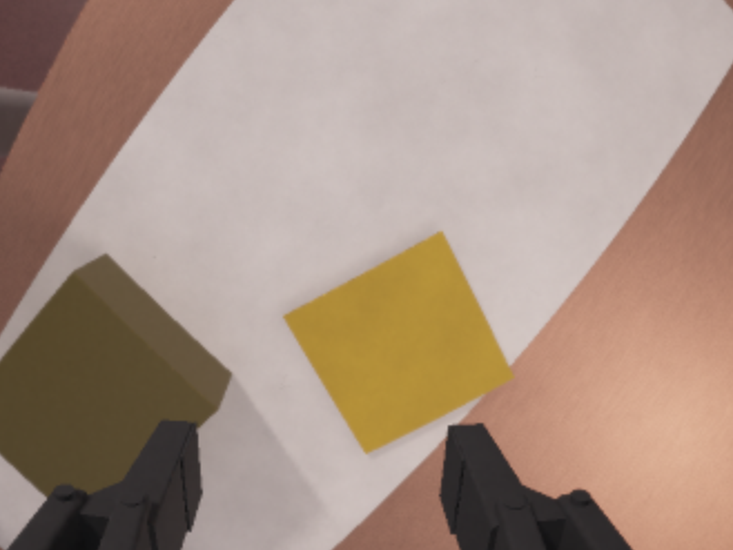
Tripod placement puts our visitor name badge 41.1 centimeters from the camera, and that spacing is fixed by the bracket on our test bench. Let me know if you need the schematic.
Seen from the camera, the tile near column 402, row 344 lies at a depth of 36.8 centimeters.
